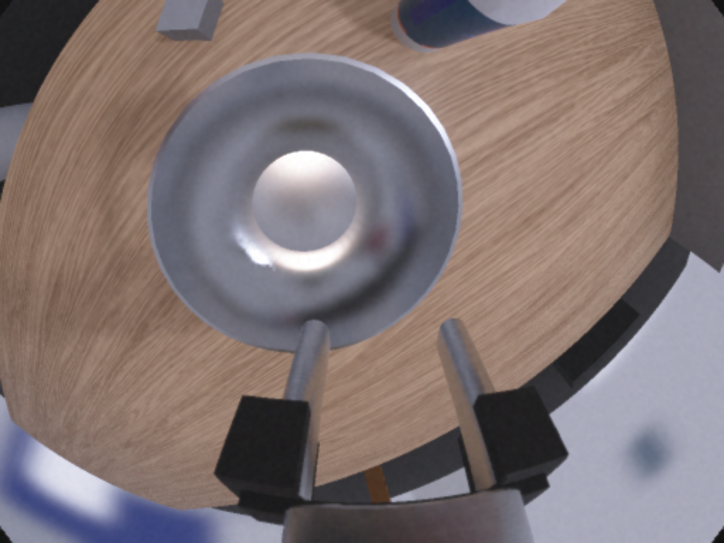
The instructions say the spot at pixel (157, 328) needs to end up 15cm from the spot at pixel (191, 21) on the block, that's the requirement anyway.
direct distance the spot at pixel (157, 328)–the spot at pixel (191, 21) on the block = 25.1cm
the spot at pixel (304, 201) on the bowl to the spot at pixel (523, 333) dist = 33.7cm
